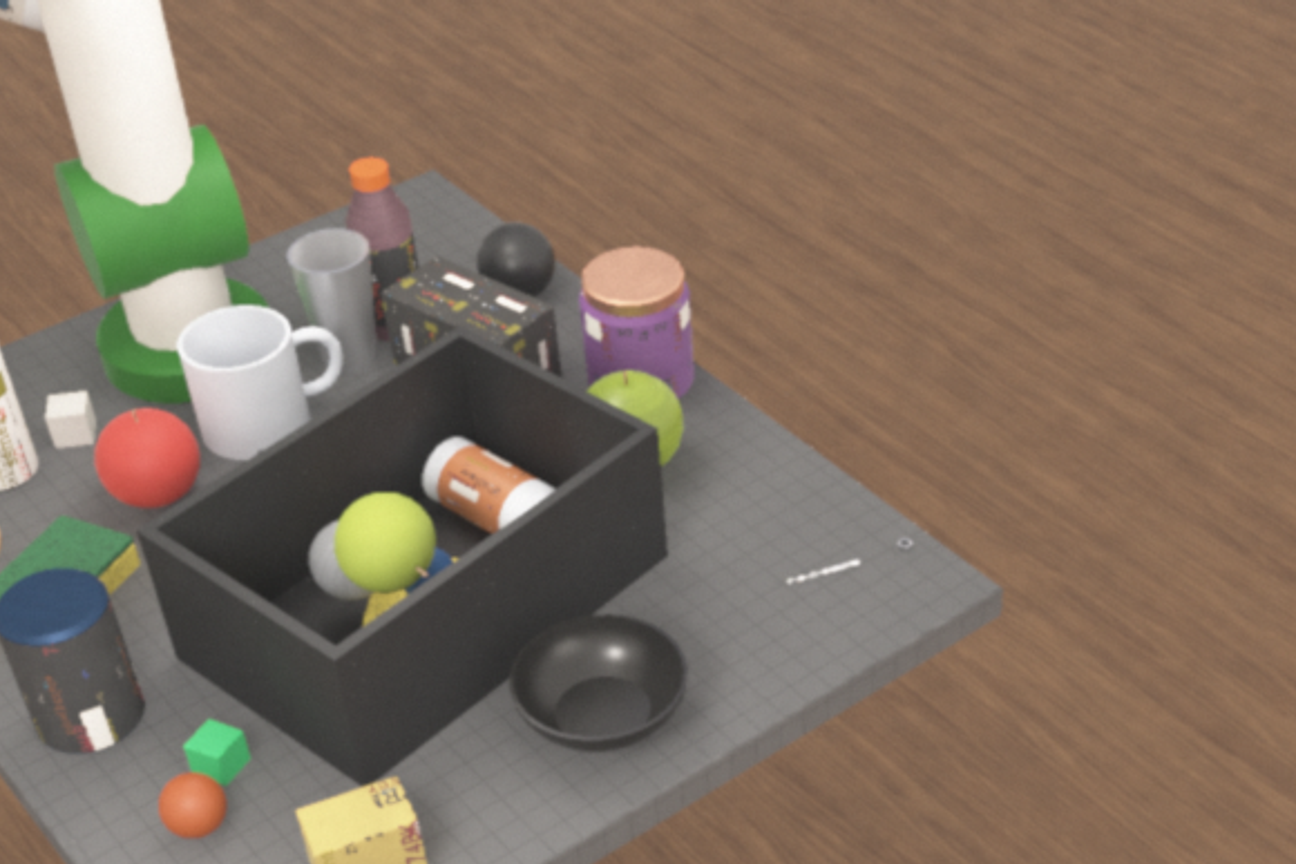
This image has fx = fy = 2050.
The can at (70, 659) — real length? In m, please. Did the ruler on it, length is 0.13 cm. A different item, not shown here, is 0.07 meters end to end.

About 0.13 meters, going by the photo. Is 0.13 cm a typo?

